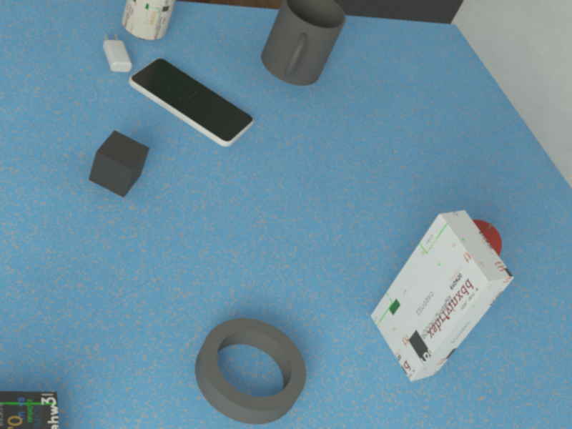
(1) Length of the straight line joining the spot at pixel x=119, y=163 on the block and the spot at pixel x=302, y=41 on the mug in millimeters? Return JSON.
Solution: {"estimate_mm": 337}
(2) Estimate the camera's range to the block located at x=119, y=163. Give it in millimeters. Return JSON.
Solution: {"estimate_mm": 974}
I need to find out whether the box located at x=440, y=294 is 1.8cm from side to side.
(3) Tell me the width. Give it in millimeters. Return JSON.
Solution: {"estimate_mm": 93}
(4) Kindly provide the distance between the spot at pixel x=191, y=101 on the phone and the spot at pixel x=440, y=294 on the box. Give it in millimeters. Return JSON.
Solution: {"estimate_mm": 424}
